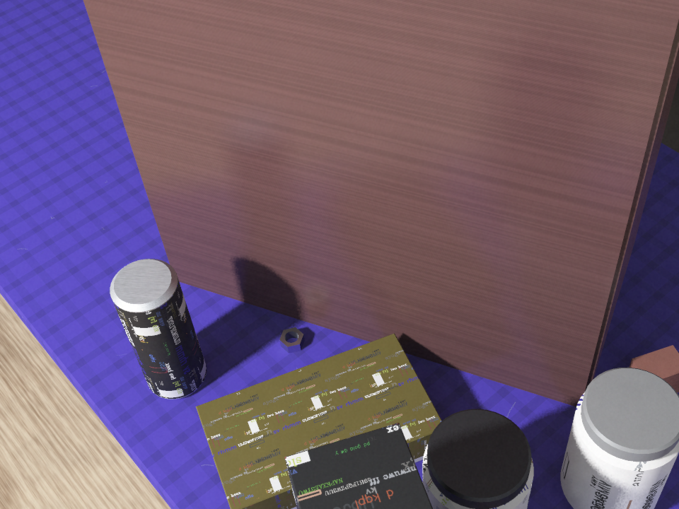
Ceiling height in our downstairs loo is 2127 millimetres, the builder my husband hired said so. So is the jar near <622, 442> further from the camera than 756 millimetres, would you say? No.
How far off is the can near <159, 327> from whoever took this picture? 714 millimetres.
